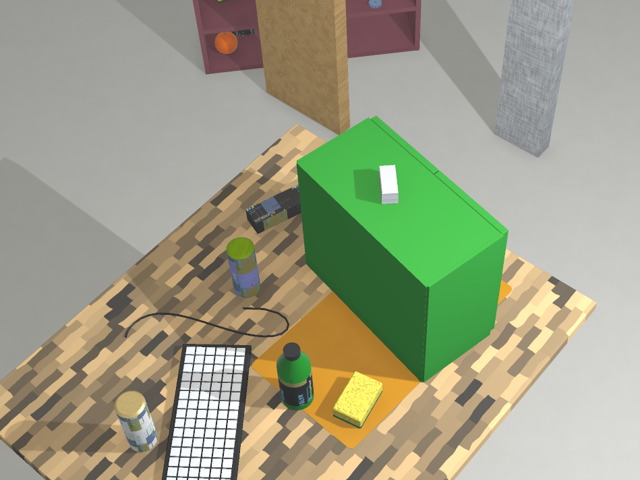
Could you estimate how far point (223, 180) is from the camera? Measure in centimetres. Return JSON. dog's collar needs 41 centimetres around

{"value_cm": 339}

